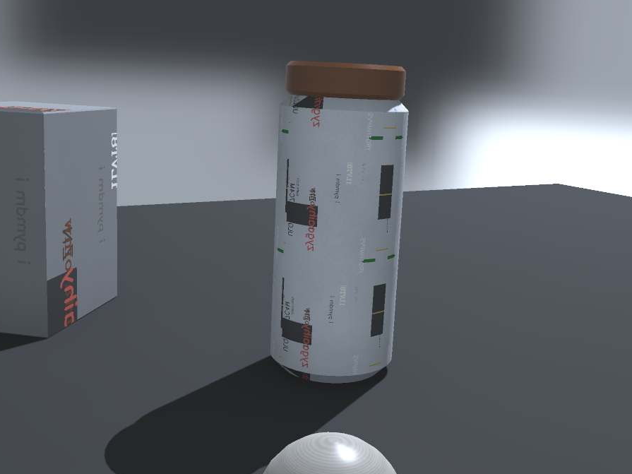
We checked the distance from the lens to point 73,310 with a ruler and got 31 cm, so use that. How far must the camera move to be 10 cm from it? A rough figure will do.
21 cm.
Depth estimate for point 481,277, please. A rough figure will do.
Approximately 41 cm.
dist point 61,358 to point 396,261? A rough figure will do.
Approximately 12 cm.
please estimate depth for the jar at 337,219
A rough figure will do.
Approximately 25 cm.
